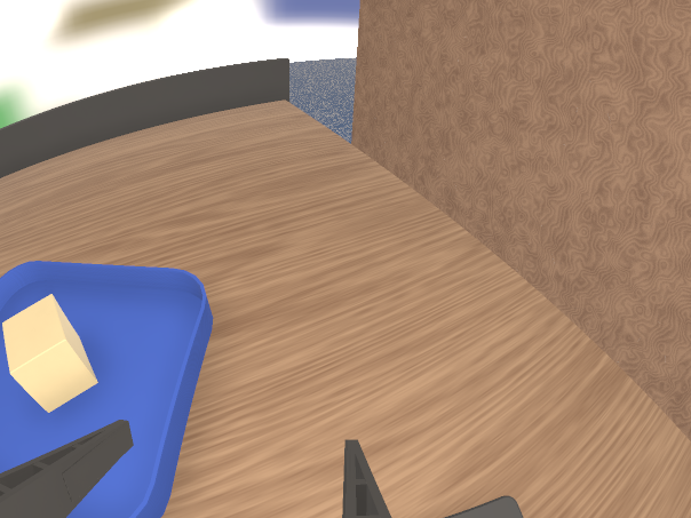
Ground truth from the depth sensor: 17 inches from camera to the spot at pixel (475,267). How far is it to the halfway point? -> 8.5 inches
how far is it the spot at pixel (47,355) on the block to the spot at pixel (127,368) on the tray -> about 3.2 inches
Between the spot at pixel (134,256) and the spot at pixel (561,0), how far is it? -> about 27.6 inches
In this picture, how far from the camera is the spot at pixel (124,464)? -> about 9 inches
